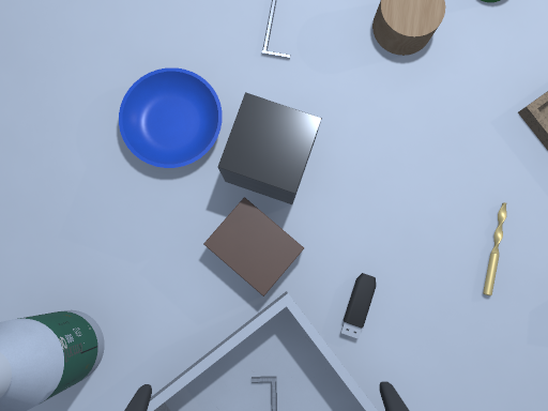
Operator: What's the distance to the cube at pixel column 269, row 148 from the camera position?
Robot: Roughly 36 cm
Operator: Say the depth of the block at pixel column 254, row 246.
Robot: Roughly 38.4 cm
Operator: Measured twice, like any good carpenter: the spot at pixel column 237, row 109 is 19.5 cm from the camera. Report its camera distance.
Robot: 19.5 cm
